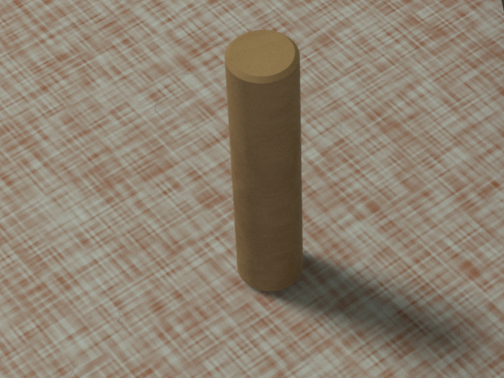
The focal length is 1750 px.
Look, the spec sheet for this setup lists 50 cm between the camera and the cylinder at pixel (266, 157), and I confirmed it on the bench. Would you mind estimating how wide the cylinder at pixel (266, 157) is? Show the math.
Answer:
Depth = 50.0 cm, as given
Opposite edges: (230, 161), (300, 160)
Span in the image = √((300 - 230)² + (161 - 160)²) = 70 px
Real span = depth · span in the image / focal length = 50.0 · 70 / 1750 = 2.0 cm
